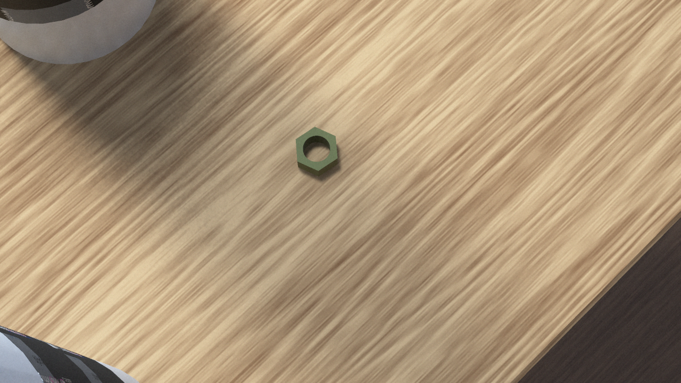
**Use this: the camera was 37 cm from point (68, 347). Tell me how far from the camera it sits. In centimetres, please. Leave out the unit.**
37

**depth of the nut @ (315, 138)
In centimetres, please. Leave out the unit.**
38.6

